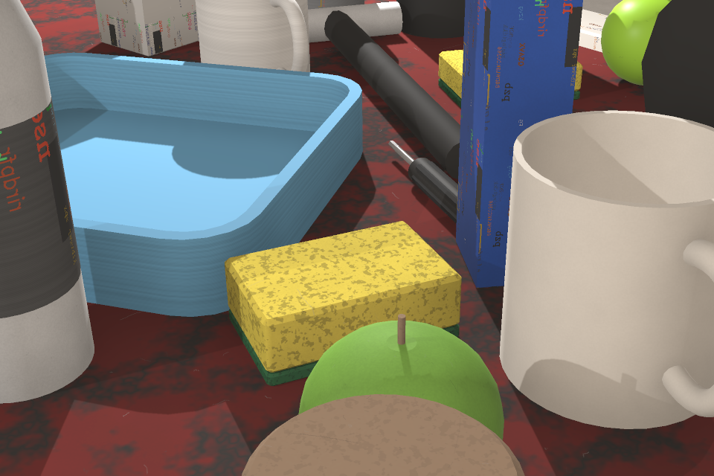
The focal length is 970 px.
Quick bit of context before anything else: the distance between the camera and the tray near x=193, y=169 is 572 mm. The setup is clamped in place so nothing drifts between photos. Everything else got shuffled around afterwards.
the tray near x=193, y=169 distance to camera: 572 mm
